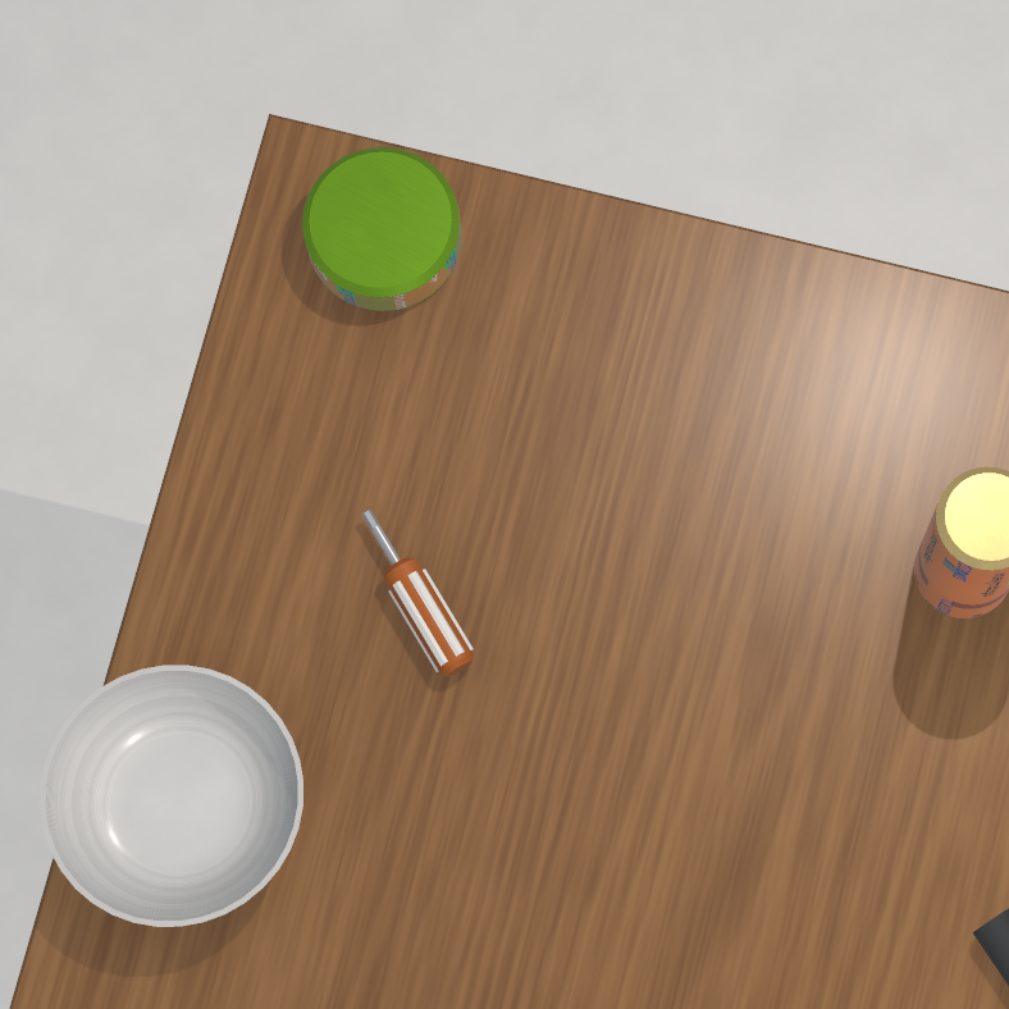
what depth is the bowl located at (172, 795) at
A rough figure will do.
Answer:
1.7 m
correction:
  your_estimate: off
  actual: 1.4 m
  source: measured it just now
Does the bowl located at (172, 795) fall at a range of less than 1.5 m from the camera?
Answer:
Yep
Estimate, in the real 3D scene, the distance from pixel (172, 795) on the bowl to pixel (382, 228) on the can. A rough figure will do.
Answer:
0.3 m
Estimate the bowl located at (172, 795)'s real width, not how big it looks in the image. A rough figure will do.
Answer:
0.1 m
